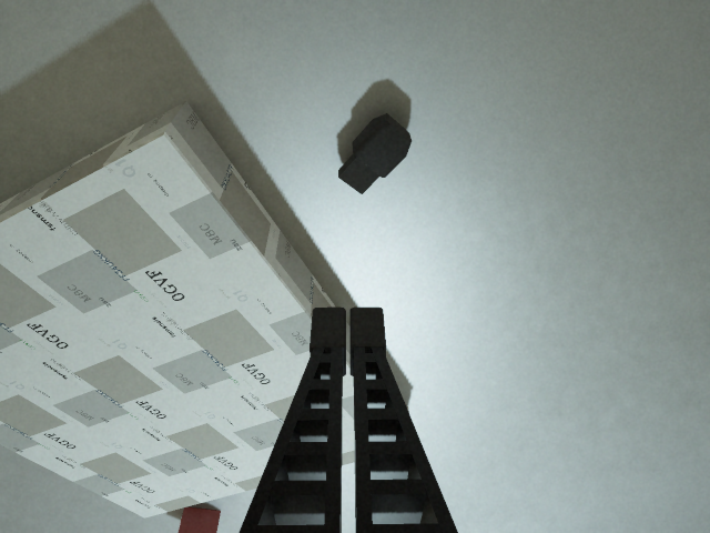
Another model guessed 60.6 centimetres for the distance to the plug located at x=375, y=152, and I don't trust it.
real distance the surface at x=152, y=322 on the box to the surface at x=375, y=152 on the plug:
13.9 centimetres
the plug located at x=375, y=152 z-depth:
19.2 centimetres
